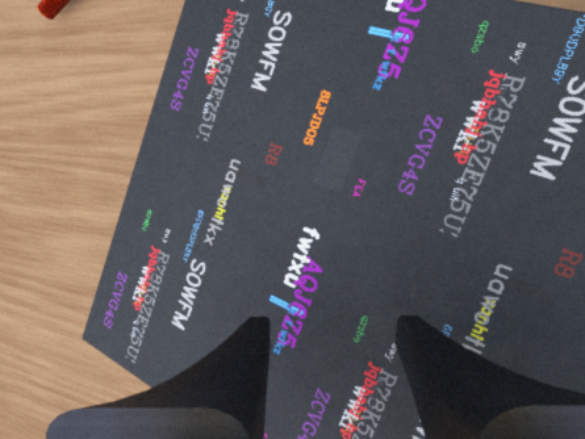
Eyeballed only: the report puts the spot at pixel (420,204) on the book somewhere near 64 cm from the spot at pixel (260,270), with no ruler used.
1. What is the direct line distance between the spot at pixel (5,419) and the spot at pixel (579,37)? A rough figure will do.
Approx. 28 cm.
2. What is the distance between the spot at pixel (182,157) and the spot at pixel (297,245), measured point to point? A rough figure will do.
Approx. 6 cm.
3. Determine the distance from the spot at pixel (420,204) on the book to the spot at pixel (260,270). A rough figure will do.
Approx. 6 cm.
